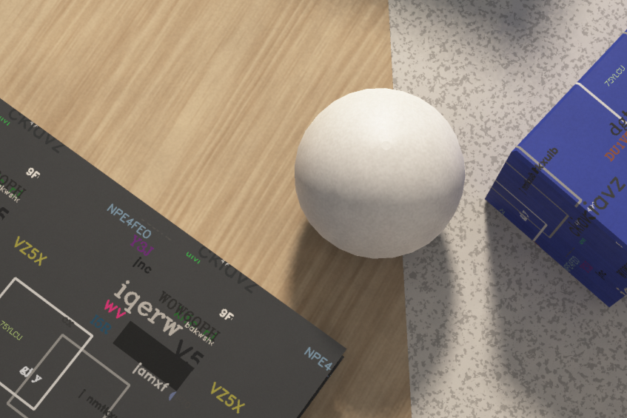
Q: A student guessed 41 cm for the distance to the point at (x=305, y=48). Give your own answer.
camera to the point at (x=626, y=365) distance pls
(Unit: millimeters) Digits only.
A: 305
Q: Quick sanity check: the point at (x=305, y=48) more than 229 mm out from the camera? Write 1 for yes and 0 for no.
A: 1
